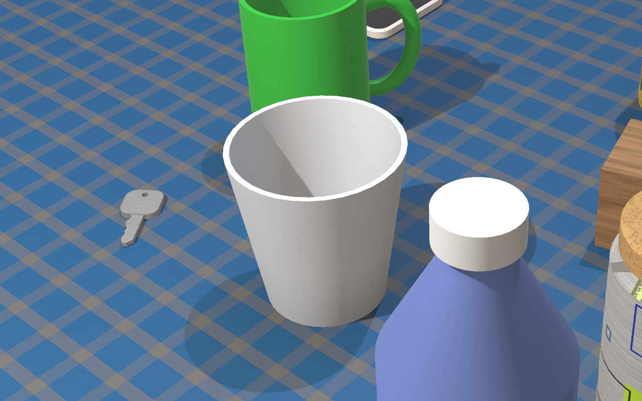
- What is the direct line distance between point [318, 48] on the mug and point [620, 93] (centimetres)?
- 21.4 cm
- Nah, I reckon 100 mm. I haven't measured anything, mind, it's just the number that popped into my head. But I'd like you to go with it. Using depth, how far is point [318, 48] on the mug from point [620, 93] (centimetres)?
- 21.4 cm
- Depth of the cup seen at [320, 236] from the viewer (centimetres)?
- 57.5 cm
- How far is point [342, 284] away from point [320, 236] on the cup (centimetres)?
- 3.8 cm
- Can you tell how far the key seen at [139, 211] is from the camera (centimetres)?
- 70.6 cm
